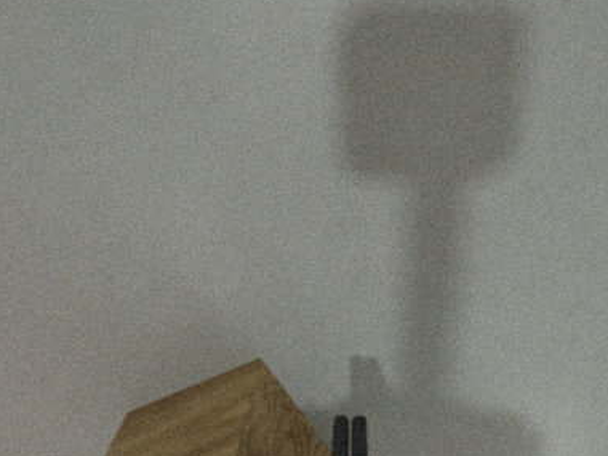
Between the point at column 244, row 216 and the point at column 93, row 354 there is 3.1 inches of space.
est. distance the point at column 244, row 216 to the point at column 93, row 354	3.1 inches
